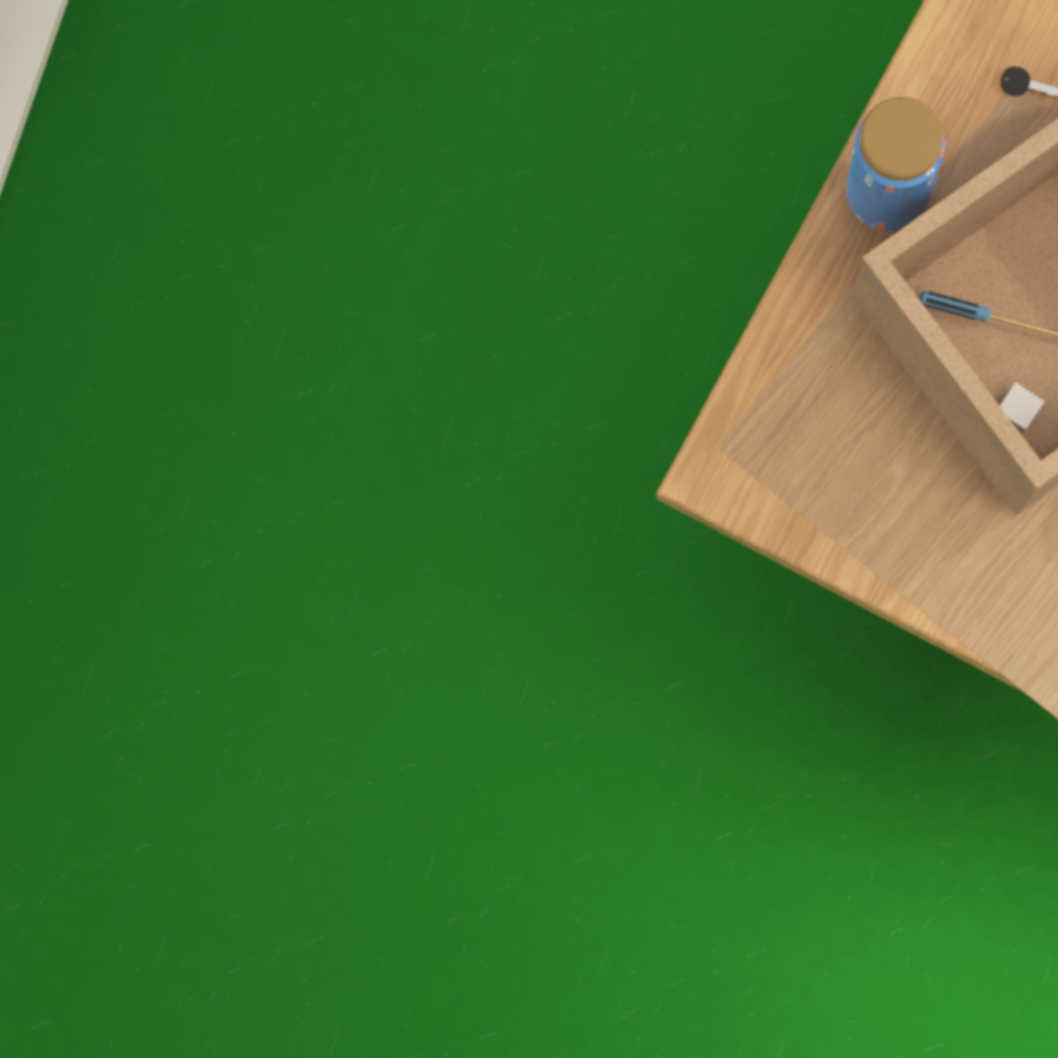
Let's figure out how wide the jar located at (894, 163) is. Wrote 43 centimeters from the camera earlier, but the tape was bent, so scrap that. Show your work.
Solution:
Distance ≈ 187.7 cm
Edge pixels: (853, 153), (936, 174)
Span in the image = √((936 - 853)² + (174 - 153)²) = 86 px
Focal length ≈ 2730 px
True span = distance · span in the image / focal length = 187.7 · 86 / 2730 = 5.9 cm
